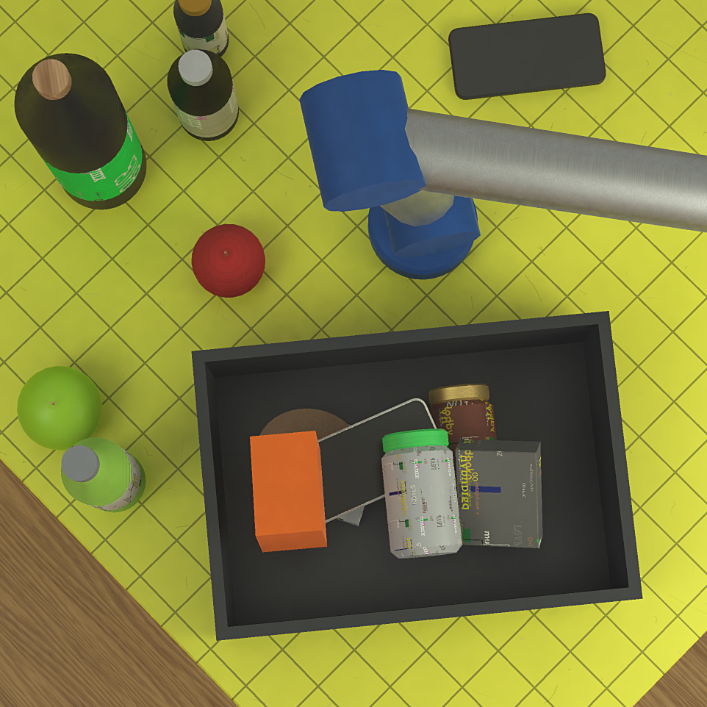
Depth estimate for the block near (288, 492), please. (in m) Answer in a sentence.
The block near (288, 492) sits 1.63 metres from the camera.
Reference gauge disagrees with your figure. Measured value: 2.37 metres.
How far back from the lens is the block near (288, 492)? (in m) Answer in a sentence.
The range from the camera to the block near (288, 492) is 2.37 metres.
